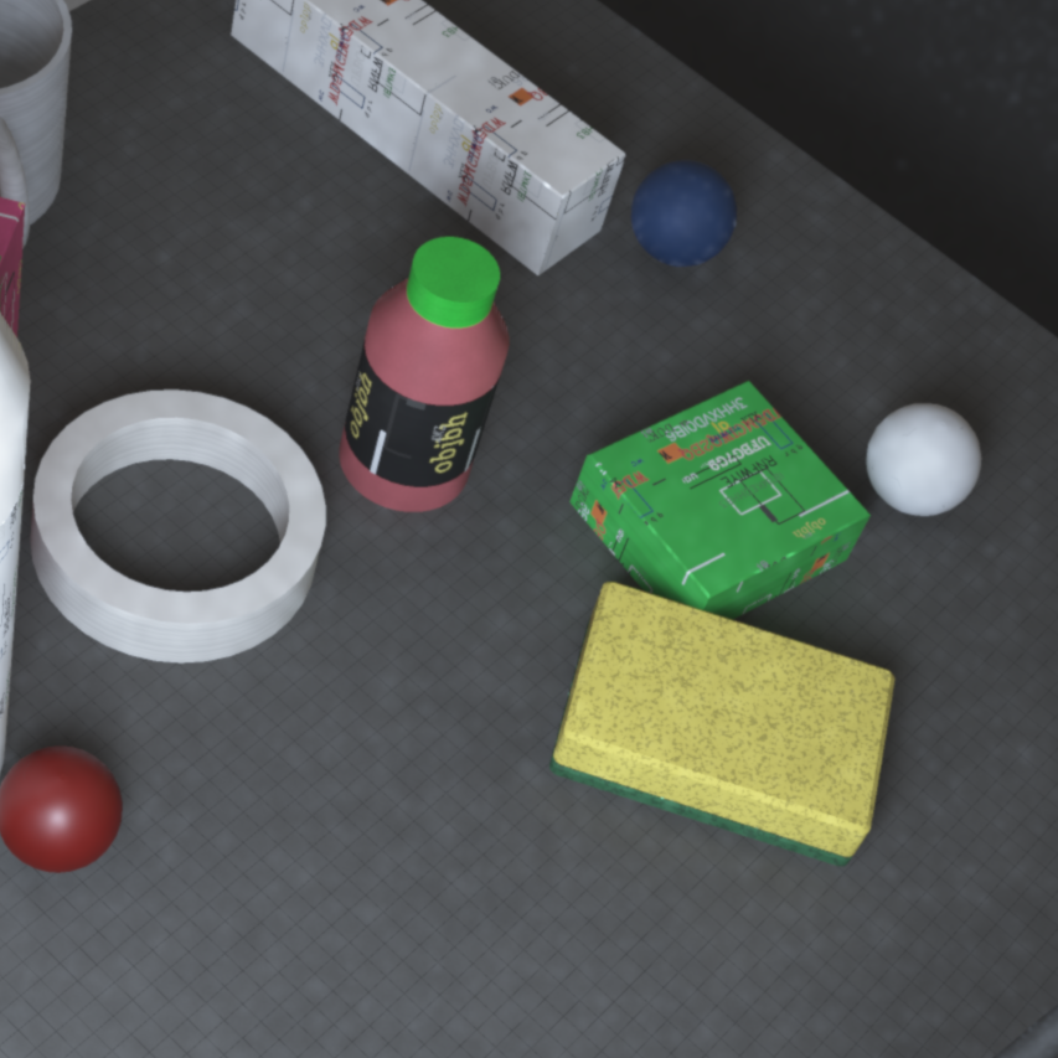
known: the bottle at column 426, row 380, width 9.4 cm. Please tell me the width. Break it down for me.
Real size = 9.4 cm (as stated)
No estimate is needed, so the answer is 9.4 cm.
